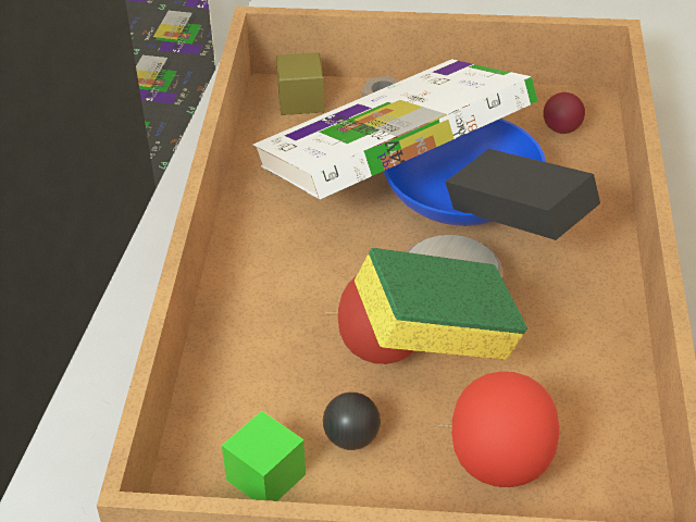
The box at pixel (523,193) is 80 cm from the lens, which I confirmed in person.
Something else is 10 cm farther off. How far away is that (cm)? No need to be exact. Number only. 90
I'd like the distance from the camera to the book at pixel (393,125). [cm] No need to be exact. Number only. 86
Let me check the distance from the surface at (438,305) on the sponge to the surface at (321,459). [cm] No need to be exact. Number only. 12
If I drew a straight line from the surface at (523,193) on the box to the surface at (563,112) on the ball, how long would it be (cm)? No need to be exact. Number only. 16
